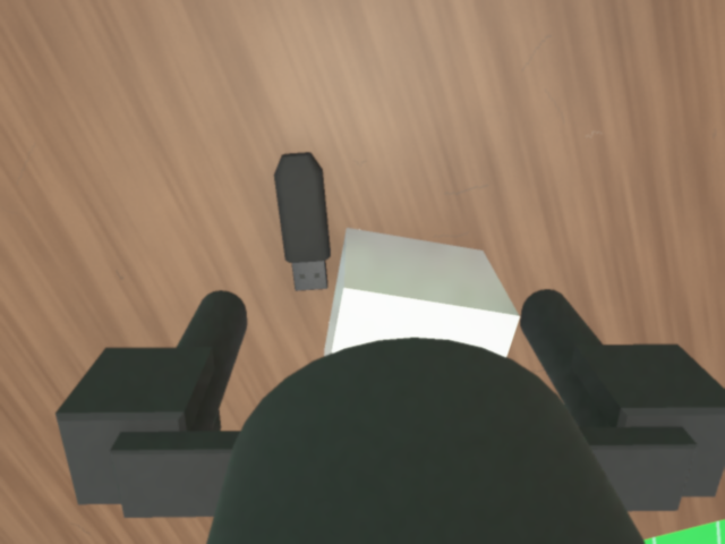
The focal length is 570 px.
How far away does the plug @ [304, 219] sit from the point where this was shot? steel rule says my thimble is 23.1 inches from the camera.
The plug @ [304, 219] sits 7.6 inches from the camera.
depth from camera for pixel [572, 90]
The camera is separated from pixel [572, 90] by 7.3 inches.
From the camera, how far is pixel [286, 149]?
Seen from the camera, pixel [286, 149] lies at a depth of 7.6 inches.
